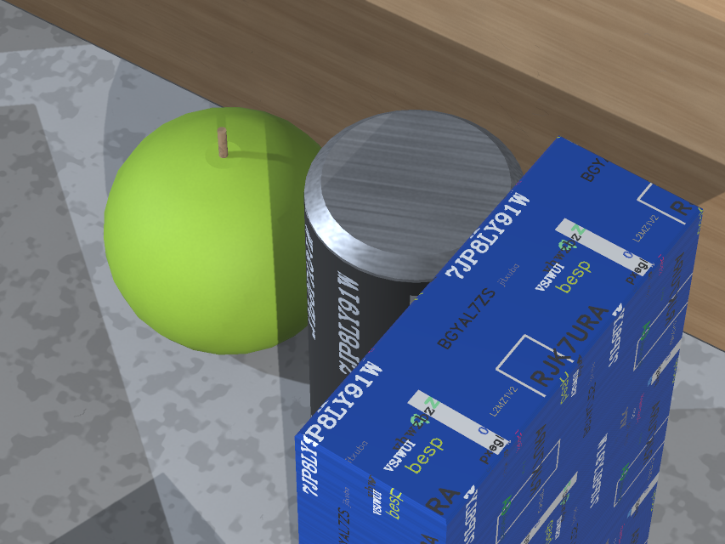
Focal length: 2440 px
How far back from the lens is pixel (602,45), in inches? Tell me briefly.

Depth: 47.5 inches.

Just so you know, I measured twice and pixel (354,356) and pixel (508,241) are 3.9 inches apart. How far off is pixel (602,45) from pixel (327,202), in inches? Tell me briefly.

Straight line: 25.7 inches.

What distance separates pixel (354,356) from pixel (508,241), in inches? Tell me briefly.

Using the given value, 3.9 inches.

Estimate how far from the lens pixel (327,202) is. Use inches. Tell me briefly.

22.5 inches.

